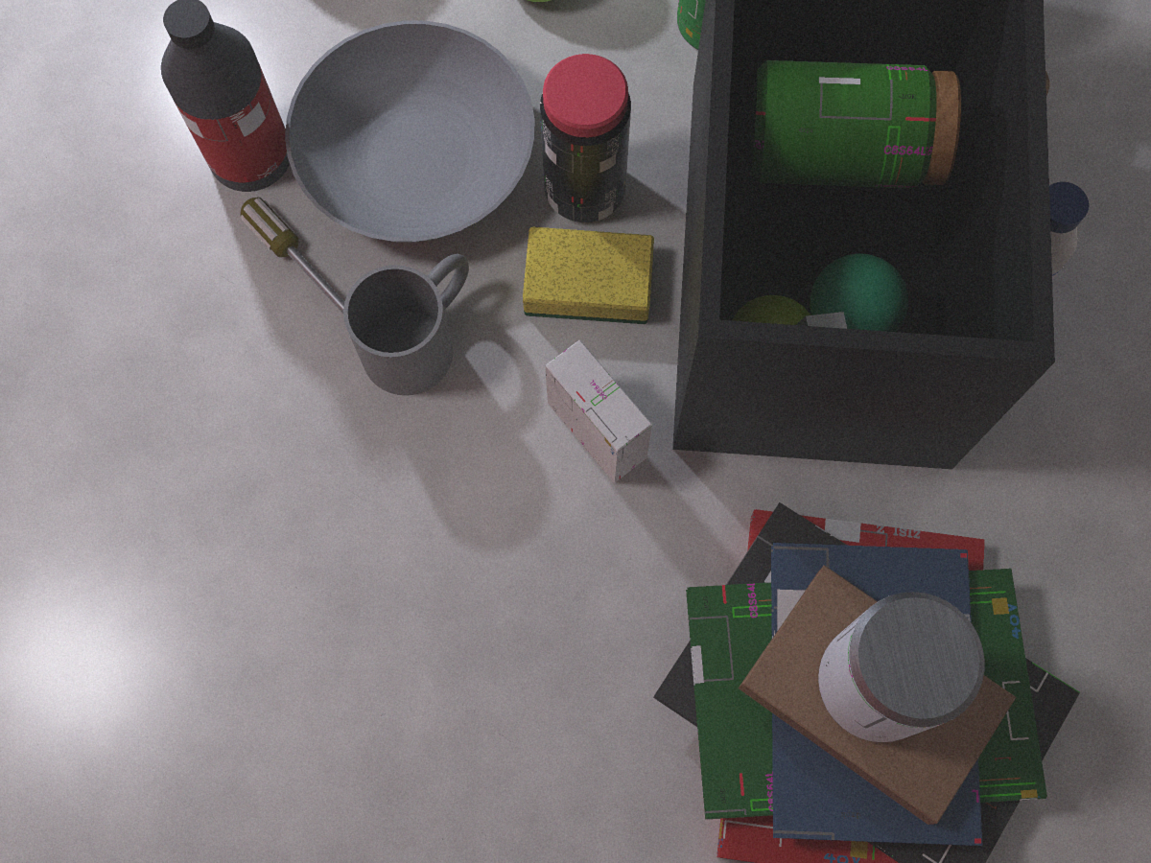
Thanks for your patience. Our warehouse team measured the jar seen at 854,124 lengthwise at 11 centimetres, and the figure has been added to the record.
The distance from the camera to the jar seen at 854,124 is 72 centimetres.
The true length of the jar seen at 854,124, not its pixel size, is 11 centimetres.
